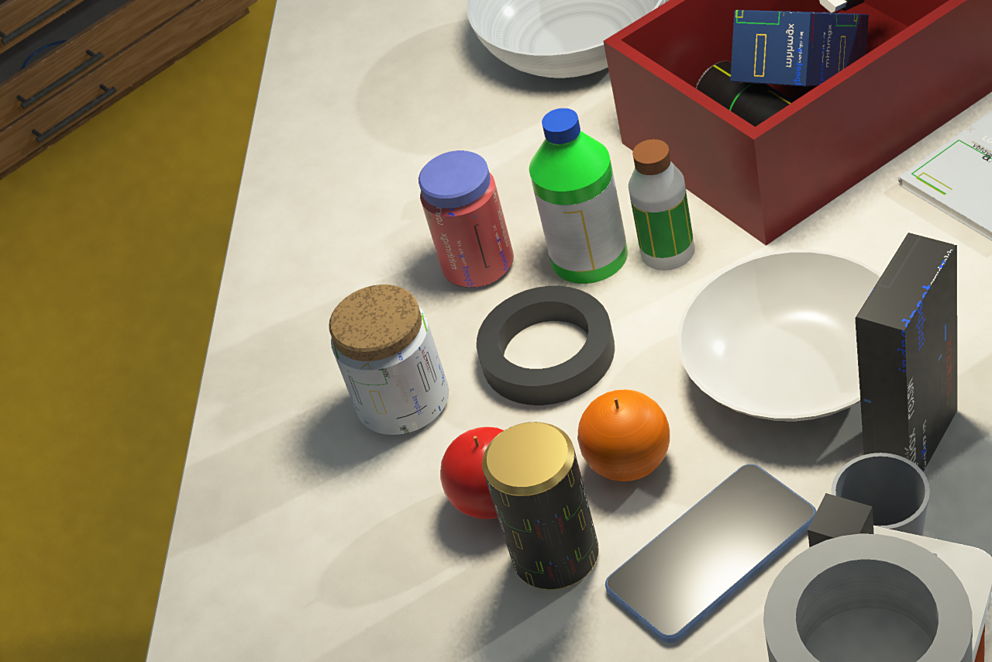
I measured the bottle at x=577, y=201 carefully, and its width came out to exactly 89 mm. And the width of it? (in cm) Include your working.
True size = 8.9 cm (your figure)
So the width is 8.9 cm.
